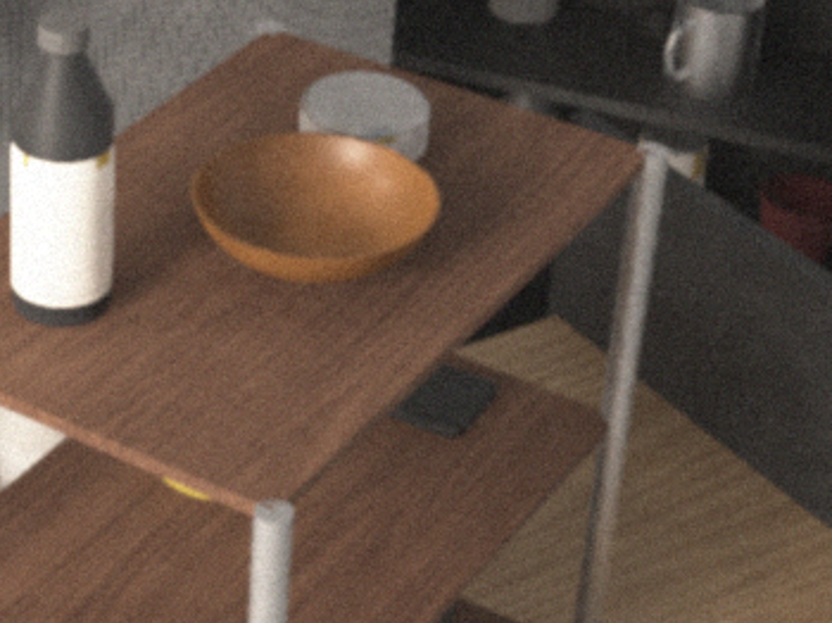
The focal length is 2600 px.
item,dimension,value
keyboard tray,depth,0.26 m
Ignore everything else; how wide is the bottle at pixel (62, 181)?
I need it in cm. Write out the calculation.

Depth ≈ 151.2 cm
Edges: (13, 168), (112, 168)
Span in the image = 112 - 13 = 99 px
Physical span = depth × span in the image / focal length = 151.2 × 99 / 2600 = 5.8 cm
